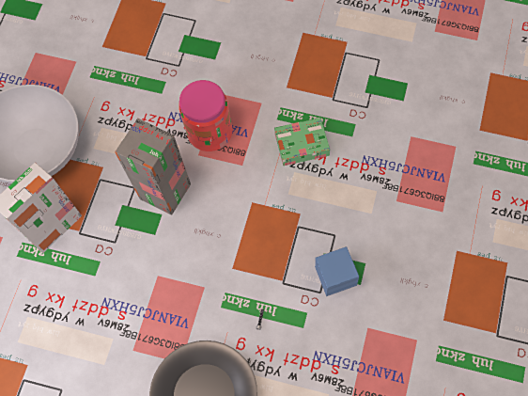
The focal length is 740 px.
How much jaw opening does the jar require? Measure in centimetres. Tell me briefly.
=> Maybe 8 centimetres.
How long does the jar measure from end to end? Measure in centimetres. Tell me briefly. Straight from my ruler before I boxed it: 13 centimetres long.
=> It's 13 centimetres long.
